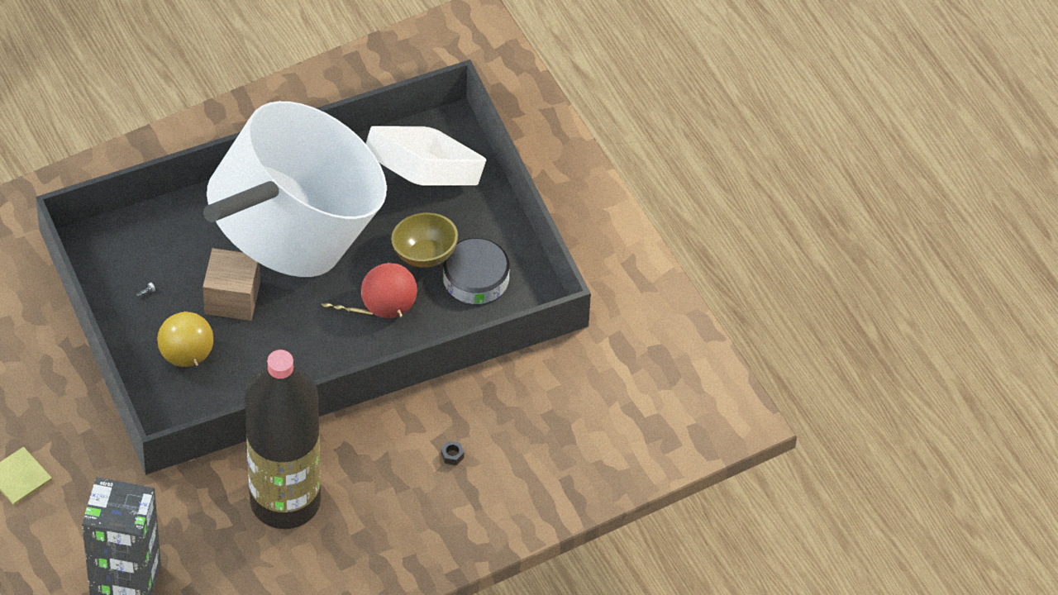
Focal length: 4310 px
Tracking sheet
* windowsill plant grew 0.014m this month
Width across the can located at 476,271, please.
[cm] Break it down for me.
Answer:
Distance ≈ 549.5 cm
Edges: (443, 271), (508, 271)
Span in pixels = 508 - 443 = 65 px
Actual span = distance * span in pixels / focal length = 549.5 * 65 / 4310 = 8.3 cm
